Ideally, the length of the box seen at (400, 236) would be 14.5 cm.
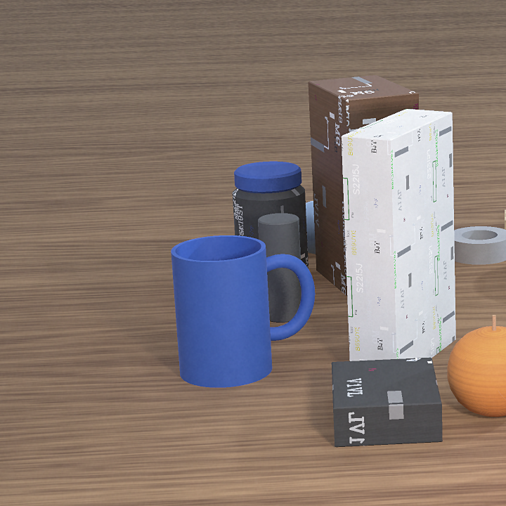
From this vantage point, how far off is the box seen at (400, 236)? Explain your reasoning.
Physical size ≈ 17.3 cm
Endpoints: (396, 113), (401, 358)
Size in the image = sqrt((401 - 396)^2 + (358 - 113)^2) = 245 px
Focal length ≈ 1490 px
Distance from the camera = focal length * physical size / size in the image = 1490 * 17.3 / 245 = 105.2 cm
